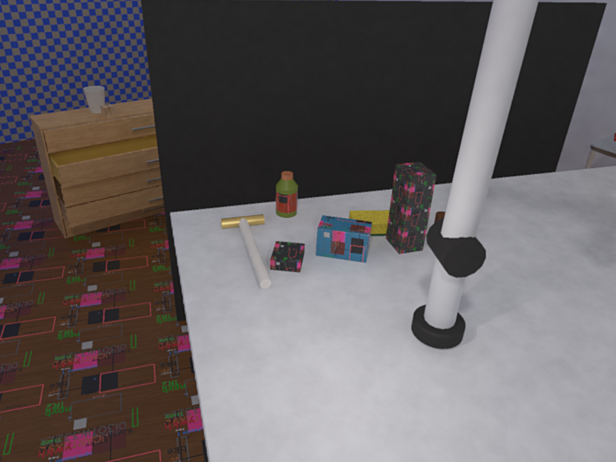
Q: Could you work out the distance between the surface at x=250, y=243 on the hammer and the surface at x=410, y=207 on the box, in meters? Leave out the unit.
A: 0.383
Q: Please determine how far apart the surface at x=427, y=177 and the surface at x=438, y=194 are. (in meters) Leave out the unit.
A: 0.405
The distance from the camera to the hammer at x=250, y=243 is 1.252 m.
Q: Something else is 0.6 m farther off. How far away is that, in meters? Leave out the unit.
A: 1.852
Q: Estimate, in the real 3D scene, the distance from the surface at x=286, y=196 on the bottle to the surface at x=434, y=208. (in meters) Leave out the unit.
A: 0.45
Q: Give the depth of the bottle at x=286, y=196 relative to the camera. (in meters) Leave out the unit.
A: 1.388
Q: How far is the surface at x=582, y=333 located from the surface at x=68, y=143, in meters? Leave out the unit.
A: 2.173
